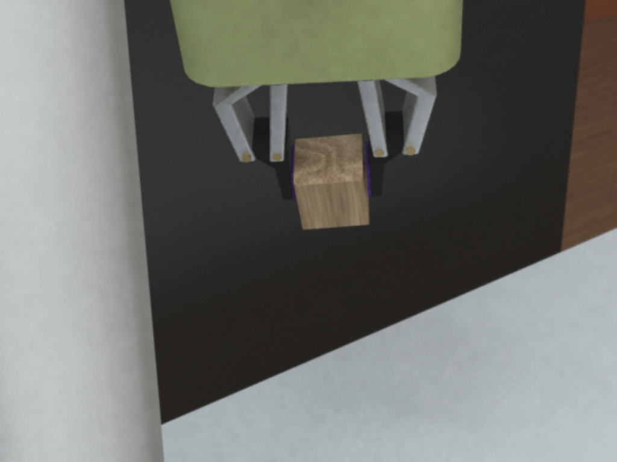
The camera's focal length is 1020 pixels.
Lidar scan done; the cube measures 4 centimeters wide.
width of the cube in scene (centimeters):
4
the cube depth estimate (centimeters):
56
